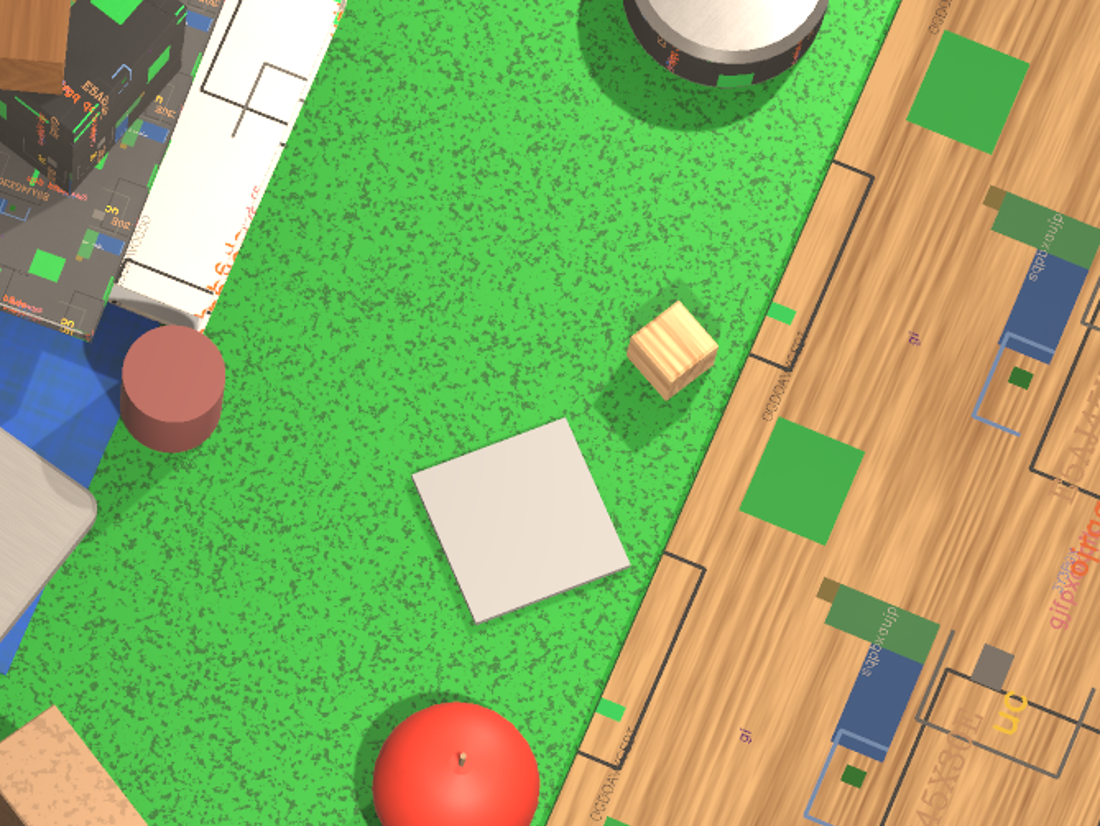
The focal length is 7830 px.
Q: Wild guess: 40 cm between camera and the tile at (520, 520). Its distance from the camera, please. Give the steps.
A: Real span ≈ 6.8 cm
Edge pixels: (444, 551), (597, 490)
Span in pixels = √((597 − 444)² + (551 − 490)²) = 165 px
Depth = focal length × real span ÷ span in pixels = 7830 × 6.8 ÷ 165 = 322.7 cm
